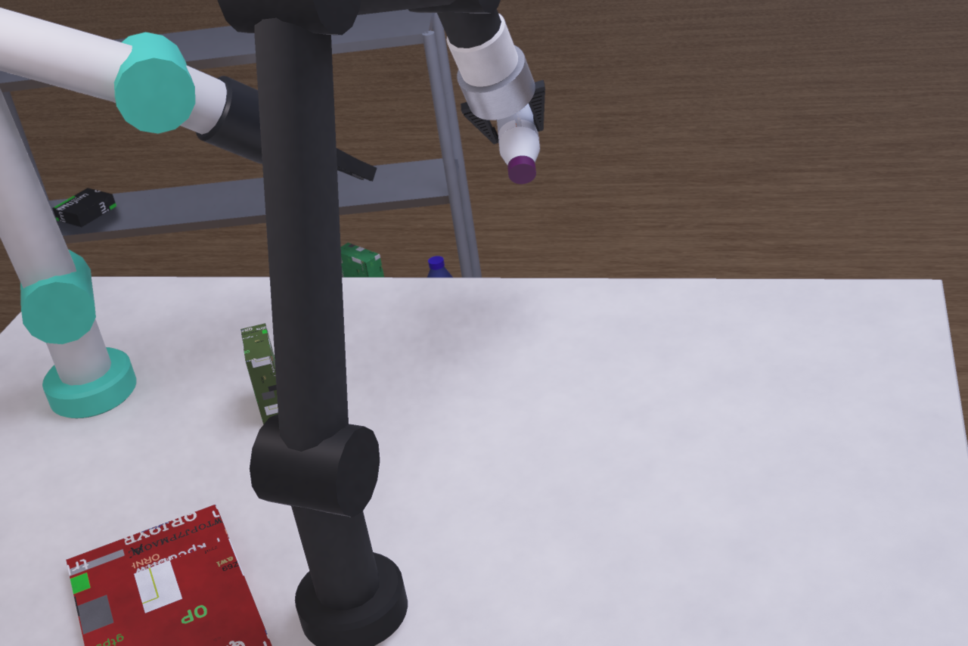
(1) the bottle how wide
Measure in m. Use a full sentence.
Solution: For the bottle, the width is 0.04 m.
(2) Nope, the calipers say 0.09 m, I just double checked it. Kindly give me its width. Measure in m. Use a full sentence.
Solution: The width of the bottle is 0.09 m.
